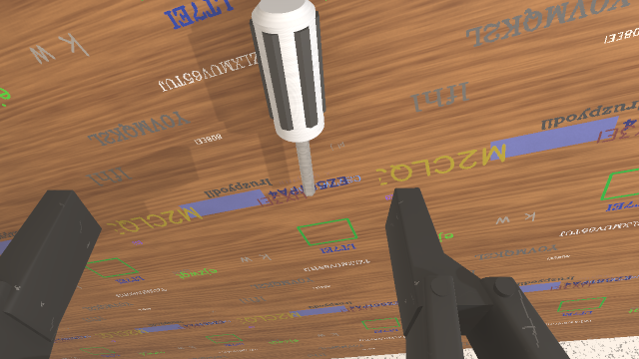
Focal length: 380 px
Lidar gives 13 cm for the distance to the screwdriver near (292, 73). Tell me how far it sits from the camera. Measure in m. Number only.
0.13
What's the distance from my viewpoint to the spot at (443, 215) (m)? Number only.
0.232
